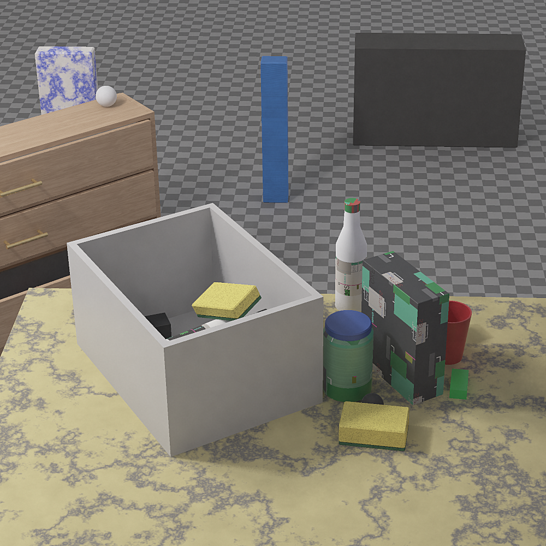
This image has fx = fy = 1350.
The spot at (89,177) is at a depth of 3.56 m.
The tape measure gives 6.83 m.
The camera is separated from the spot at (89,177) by 6.83 m.
